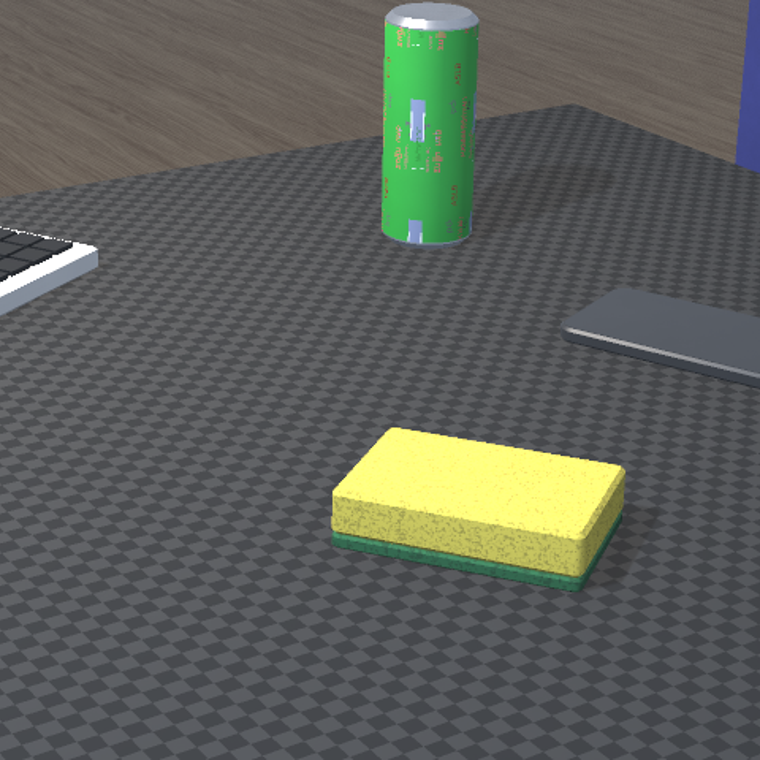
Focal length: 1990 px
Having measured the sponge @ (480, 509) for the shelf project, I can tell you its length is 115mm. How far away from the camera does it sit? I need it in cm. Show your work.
Actual size: about 11.5 cm (as stated)
Endpoints: (339, 484), (615, 532)
Apparent size = sqrt((615 - 339)^2 + (532 - 484)^2) = 280 px
Distance = focal length * actual size / apparent size = 1990 * 11.5 / 280 = 81.7 cm
